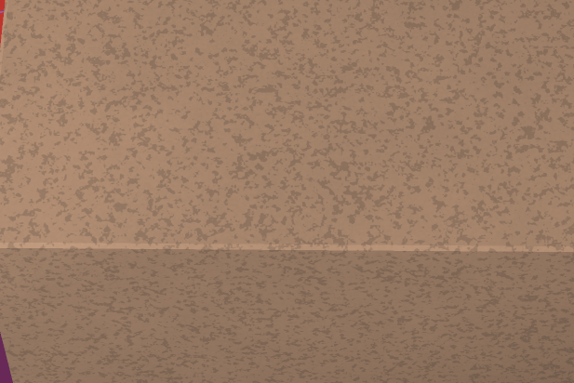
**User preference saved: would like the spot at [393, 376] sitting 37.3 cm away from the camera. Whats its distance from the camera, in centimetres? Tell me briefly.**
Estimated at 46.3 cm.

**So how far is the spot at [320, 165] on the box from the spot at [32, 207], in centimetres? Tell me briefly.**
Somewhere around 5.8 cm.

